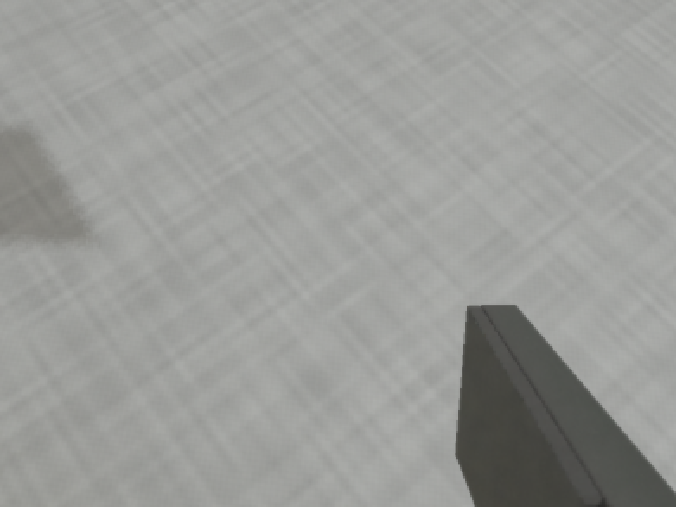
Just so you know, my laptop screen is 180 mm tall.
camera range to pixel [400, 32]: 242 mm
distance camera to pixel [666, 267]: 212 mm
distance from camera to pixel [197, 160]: 209 mm
